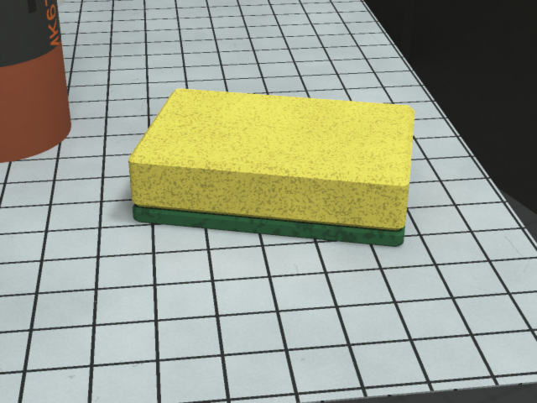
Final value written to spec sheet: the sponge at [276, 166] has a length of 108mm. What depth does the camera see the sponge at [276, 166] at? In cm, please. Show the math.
Real size ~ 10.8 cm (from the question)
Opposite edges: (132, 153), (410, 176)
Size in pixels = sqrt((410 - 132)**2 + (176 - 153)**2) = 279 px
Focal length ~ 900 px
Distance = focal length * real size / size in pixels = 900 * 10.8 / 279 = 34.8 cm
